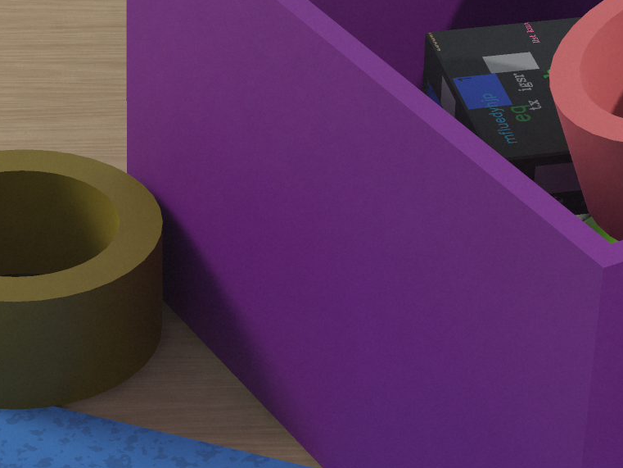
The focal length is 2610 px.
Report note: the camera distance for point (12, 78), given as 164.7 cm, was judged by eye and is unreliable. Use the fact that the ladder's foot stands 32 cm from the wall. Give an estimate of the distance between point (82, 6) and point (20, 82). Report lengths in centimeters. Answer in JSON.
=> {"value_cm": 8}
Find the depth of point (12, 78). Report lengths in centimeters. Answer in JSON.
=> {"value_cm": 118.6}
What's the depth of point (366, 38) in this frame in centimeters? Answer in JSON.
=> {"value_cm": 105.1}
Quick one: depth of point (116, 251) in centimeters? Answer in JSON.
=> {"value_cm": 97.3}
